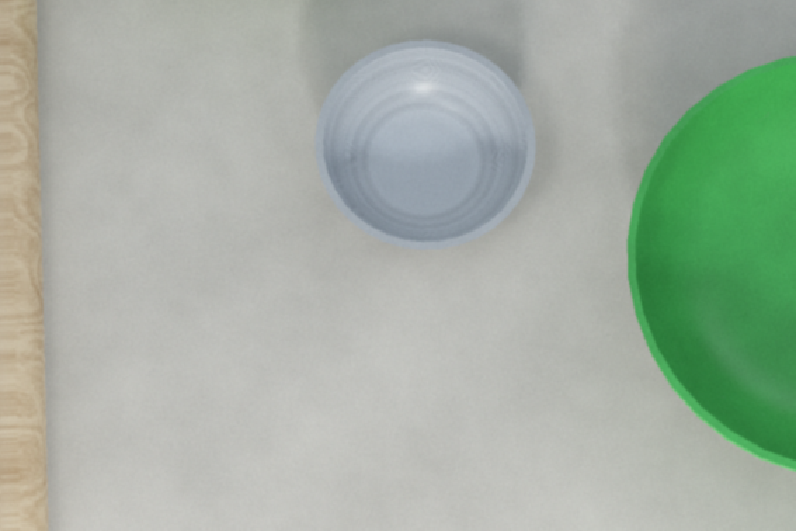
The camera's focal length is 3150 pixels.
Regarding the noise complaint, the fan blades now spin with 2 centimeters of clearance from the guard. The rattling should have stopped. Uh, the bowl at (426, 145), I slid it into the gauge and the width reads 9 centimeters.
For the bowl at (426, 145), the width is 9 centimeters.
